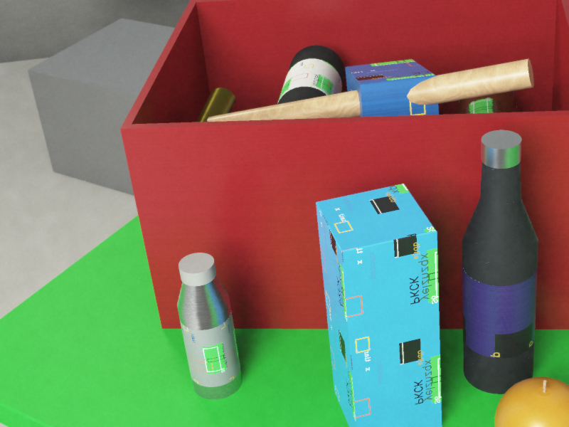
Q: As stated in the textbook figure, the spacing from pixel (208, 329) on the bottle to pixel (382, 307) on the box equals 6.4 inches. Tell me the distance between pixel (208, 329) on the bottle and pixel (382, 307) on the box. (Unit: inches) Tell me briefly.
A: From what you told me, 6.4 inches.
